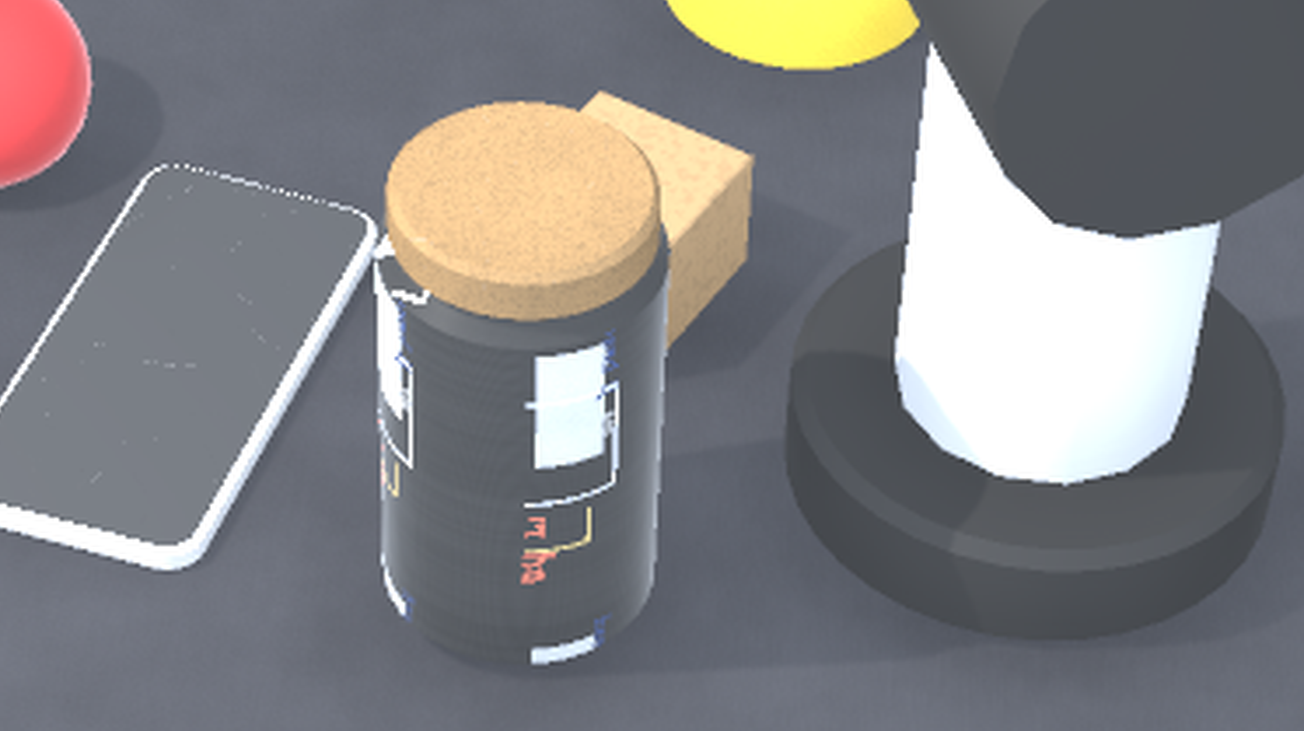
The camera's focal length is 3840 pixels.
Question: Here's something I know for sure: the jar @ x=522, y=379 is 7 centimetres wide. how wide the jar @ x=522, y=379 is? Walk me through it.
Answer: Actual size ~ 7.0 cm (your figure)
Answer: 7.0 cm
